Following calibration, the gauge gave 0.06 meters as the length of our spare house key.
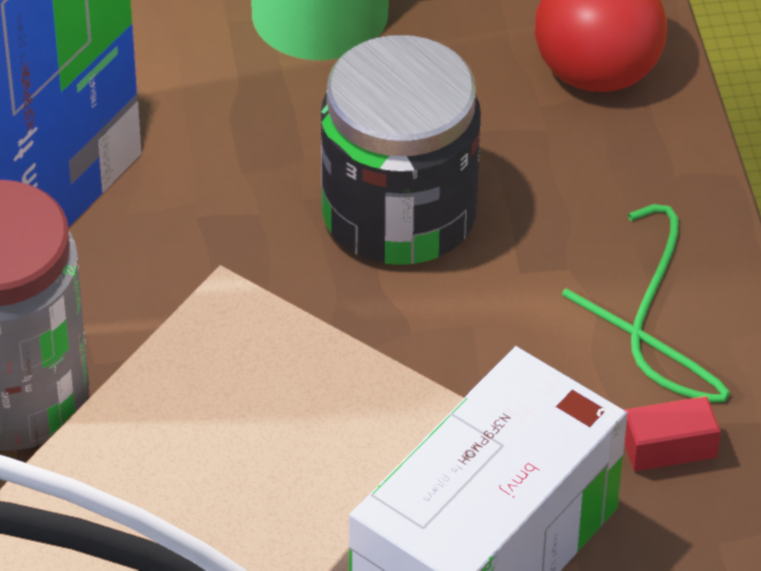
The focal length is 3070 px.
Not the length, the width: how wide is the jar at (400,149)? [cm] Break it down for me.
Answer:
Distance: about 152.5 cm
Edge pixels: (321, 150), (478, 150)
Size in the image = 478 - 321 = 157 px
Real size = distance * size in the image / focal length = 152.5 * 157 / 3070 = 7.8 cm
